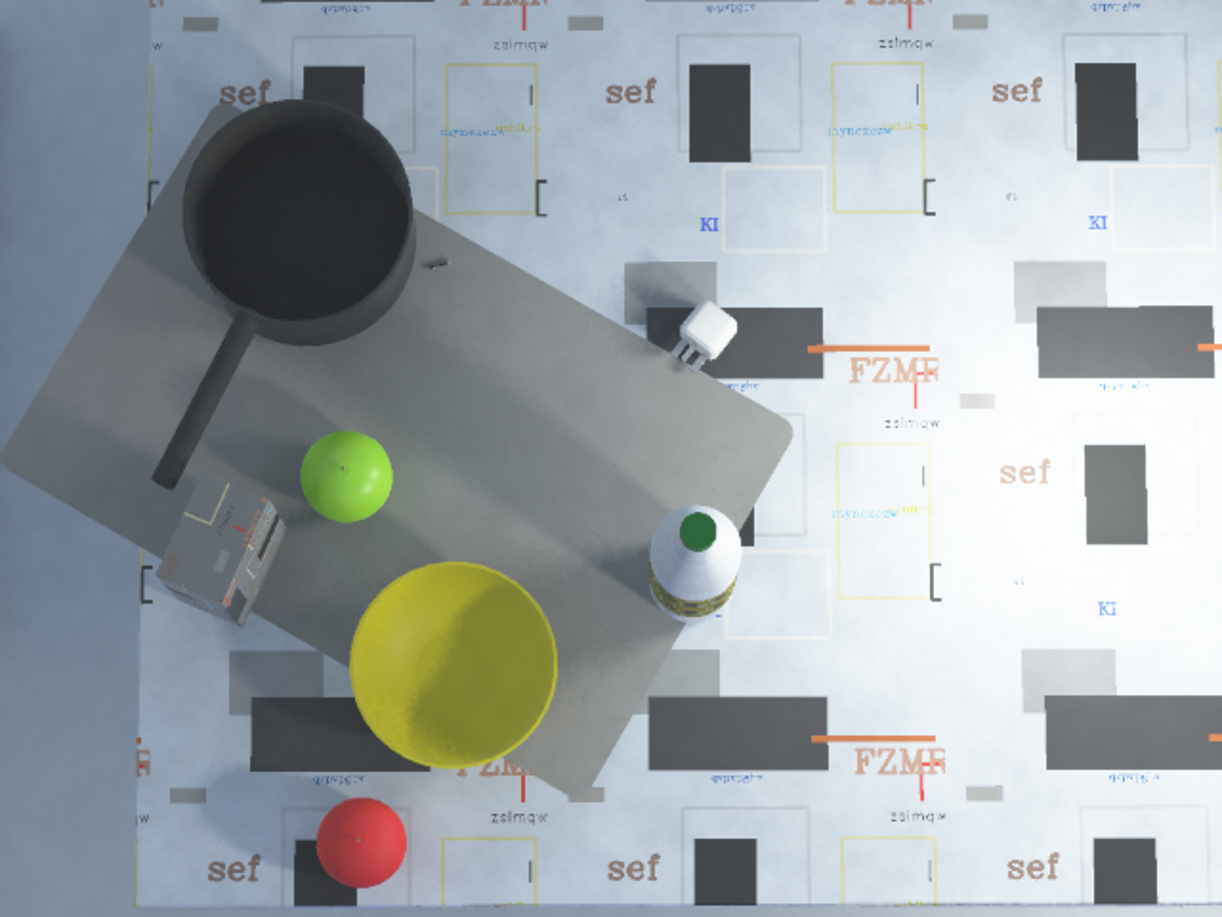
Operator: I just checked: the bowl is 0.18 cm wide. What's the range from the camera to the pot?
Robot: 3.38 meters
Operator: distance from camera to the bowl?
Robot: 3.32 meters
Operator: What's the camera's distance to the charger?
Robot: 3.33 meters
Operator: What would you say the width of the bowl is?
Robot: It looks closer to 0.18 meters, so I'd double-check that 0.18 cm.
